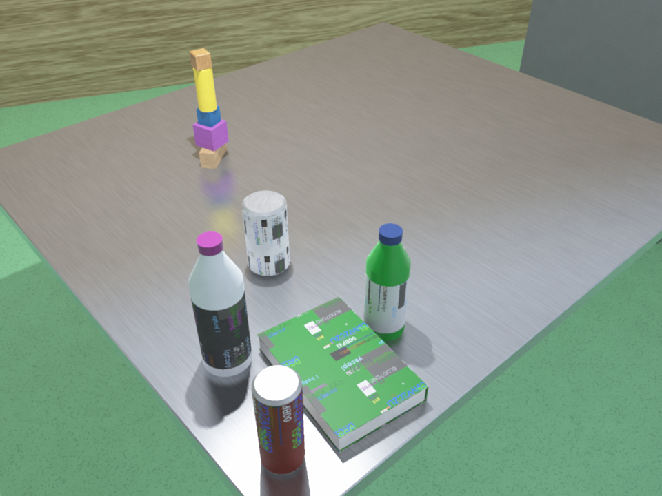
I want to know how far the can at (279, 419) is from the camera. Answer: About 65.7 centimeters
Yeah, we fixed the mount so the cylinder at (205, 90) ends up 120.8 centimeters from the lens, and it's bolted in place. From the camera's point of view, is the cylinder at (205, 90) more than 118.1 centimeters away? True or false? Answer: True
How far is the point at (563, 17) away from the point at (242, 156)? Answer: About 128.2 centimeters
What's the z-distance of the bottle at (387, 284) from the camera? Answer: About 85.5 centimeters
